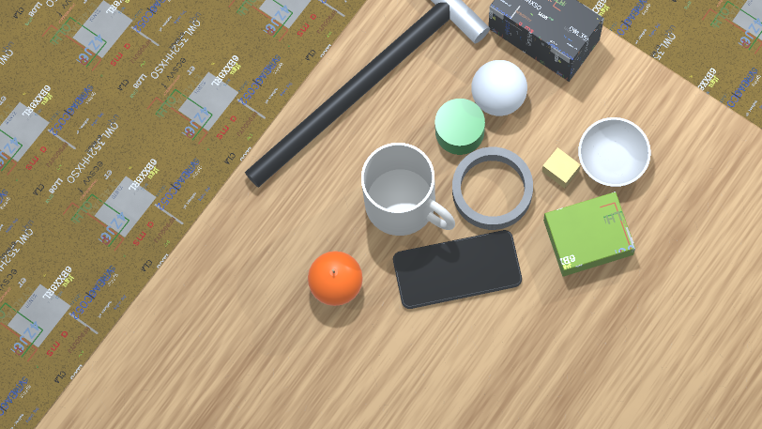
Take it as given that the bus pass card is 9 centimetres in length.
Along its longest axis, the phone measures 14 centimetres.
